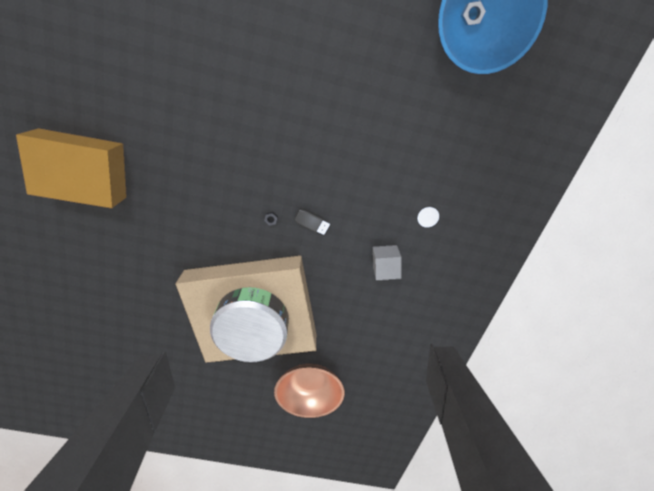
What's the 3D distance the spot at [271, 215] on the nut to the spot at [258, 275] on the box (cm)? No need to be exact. 7
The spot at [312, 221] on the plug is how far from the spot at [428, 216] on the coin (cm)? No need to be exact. 13
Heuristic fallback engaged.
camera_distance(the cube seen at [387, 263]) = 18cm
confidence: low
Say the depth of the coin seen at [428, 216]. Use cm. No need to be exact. 42
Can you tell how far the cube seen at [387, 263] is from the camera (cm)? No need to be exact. 42
